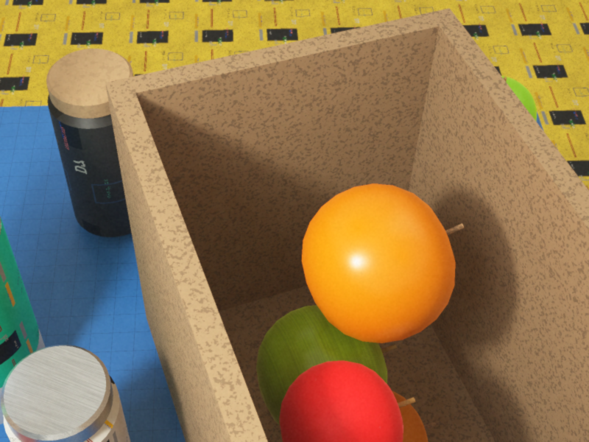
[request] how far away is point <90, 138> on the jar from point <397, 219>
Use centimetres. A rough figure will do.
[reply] ~26 cm.
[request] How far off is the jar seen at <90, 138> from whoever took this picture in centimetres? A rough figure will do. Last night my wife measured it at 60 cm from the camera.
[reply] 60 cm.
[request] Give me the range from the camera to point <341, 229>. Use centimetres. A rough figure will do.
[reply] ~43 cm.
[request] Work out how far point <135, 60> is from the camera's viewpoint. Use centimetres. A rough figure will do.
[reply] ~213 cm.
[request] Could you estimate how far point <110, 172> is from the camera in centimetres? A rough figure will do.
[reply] ~63 cm.
